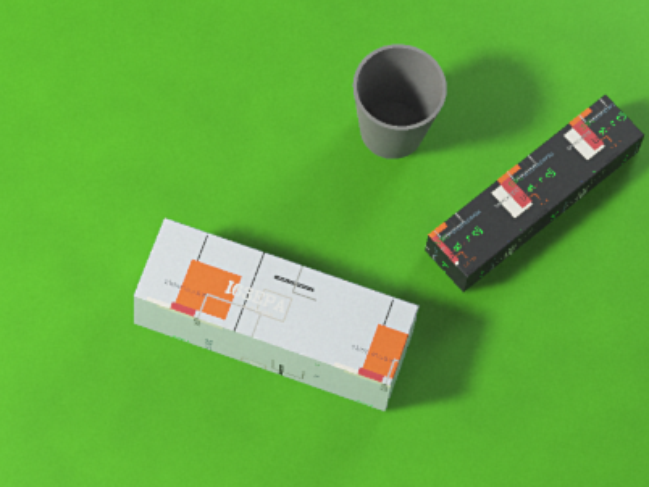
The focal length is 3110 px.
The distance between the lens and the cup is 2.55 m.
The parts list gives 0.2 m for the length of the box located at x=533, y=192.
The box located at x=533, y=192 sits 2.5 m from the camera.
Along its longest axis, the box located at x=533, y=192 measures 0.2 m.
